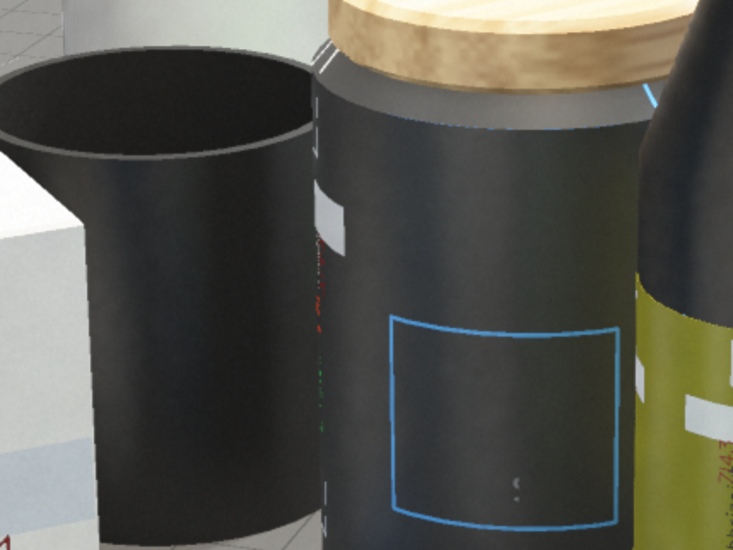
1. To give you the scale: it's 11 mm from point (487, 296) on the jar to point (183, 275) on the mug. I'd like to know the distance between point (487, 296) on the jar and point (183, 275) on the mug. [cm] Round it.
Roughly 11 cm. The 11 mm figure must have the wrong number or unit.
